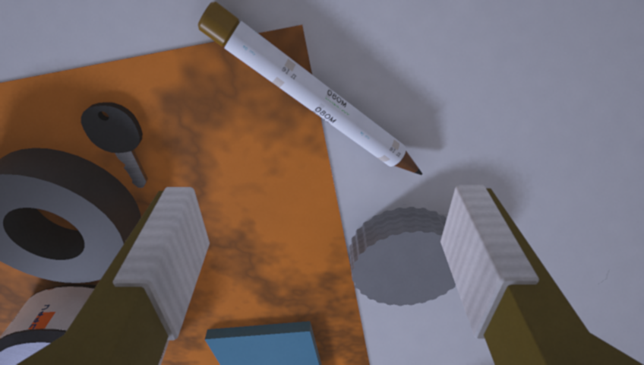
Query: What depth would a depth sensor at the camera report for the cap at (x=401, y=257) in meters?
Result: 0.169
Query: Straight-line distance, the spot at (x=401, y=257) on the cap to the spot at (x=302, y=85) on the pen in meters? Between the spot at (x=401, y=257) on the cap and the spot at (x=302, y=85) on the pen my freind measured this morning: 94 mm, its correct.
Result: 0.094
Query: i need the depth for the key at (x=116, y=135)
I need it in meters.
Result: 0.144
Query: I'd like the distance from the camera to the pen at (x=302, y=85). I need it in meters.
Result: 0.124
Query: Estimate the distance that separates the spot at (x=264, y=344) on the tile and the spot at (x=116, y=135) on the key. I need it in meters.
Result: 0.16
